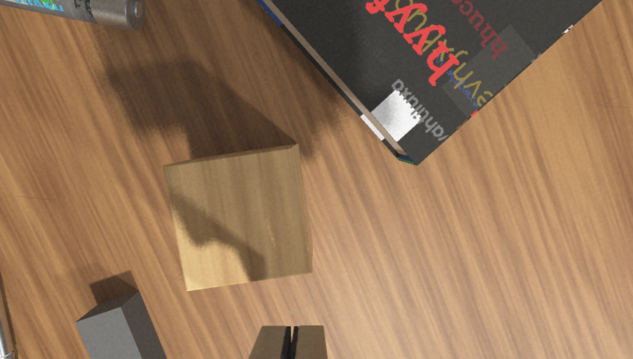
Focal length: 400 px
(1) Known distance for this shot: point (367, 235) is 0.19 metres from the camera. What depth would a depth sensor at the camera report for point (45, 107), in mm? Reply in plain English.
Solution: It's 182 mm away.
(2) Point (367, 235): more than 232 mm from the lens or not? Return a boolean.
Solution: false
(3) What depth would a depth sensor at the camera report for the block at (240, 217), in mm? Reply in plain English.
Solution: The camera is 141 mm from the block at (240, 217).
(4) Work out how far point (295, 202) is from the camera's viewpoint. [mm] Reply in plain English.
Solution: The camera is 141 mm from point (295, 202).
